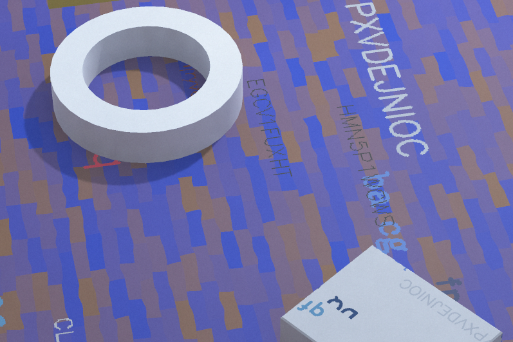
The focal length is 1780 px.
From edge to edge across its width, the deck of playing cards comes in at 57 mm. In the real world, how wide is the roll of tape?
112 mm
